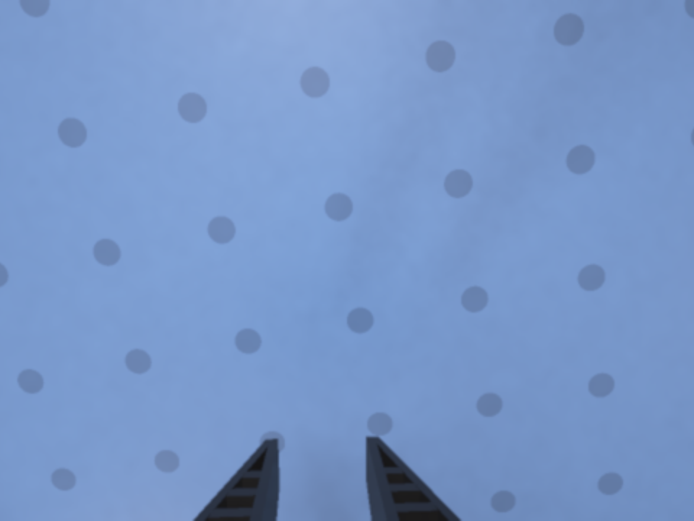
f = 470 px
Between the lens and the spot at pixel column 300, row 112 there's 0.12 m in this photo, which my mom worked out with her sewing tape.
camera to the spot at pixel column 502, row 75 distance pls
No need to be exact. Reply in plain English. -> The spot at pixel column 502, row 75 has a depth from the camera of 0.12 m.
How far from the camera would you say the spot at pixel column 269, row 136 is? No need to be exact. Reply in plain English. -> The z-distance from the camera to the spot at pixel column 269, row 136 is 0.12 m.
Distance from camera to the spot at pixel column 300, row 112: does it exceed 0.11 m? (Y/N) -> Y
